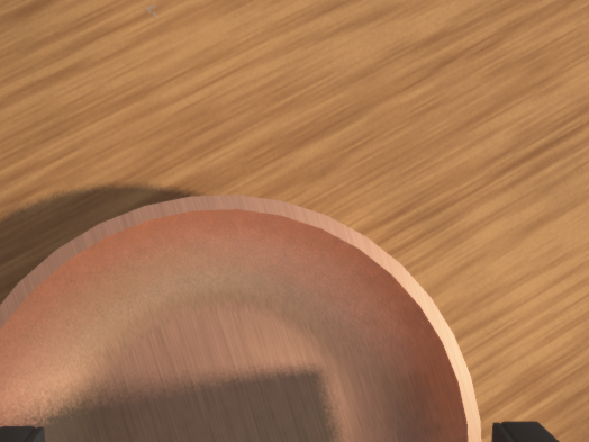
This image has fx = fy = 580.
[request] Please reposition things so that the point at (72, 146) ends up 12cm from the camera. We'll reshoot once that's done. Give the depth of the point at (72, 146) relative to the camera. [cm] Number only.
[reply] 13
